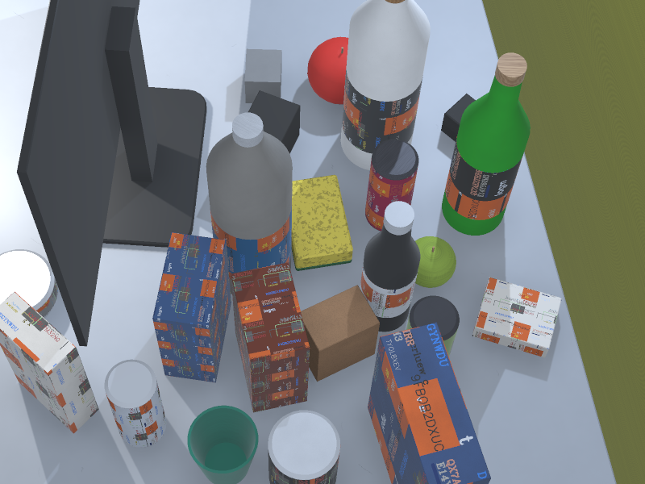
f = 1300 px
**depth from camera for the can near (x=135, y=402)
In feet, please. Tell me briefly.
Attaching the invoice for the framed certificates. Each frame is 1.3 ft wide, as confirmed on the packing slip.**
Depth: 4.3 ft.

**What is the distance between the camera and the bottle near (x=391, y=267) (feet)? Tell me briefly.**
4.5 ft from the camera.

